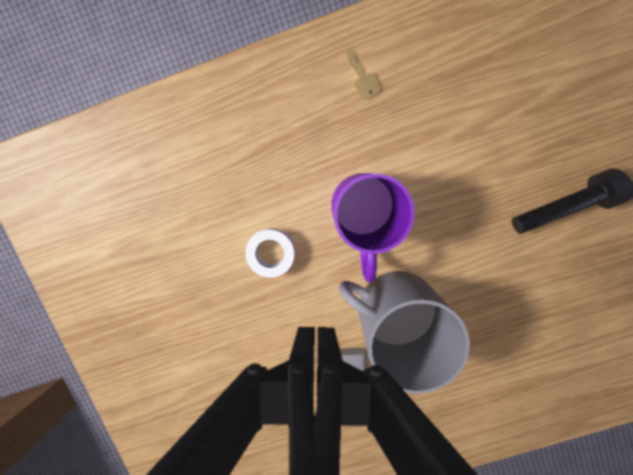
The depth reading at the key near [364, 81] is 369 mm.
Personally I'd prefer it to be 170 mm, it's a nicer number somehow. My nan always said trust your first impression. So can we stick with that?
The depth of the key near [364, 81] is 369 mm.
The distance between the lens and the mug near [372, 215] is 394 mm.
